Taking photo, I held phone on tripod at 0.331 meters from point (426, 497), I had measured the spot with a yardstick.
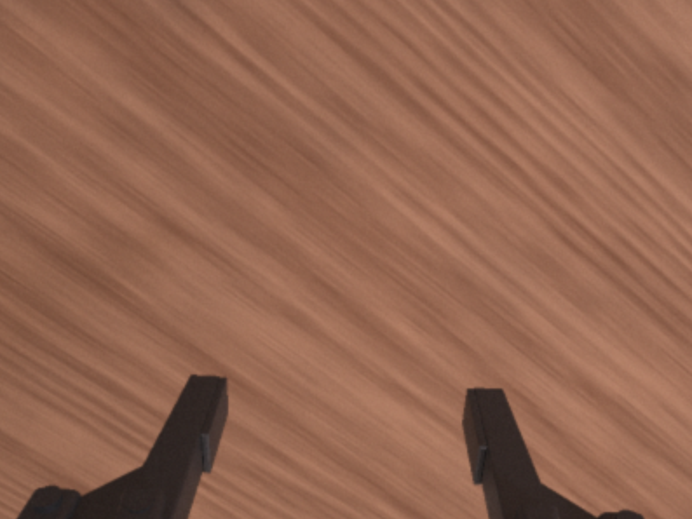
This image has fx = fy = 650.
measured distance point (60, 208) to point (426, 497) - 0.219 meters
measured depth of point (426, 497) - 0.331 meters
